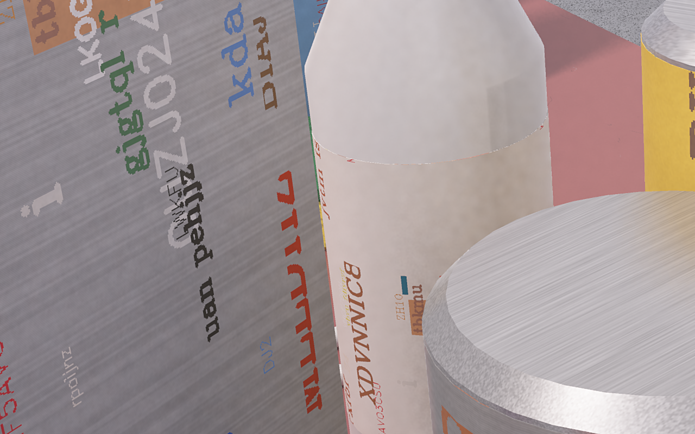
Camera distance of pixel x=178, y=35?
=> 24.4 centimeters
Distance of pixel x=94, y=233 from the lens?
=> 23.7 centimeters
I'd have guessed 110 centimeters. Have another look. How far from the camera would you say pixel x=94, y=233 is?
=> 23.7 centimeters
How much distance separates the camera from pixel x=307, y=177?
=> 27.6 centimeters
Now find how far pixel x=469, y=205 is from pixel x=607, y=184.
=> 20.4 centimeters
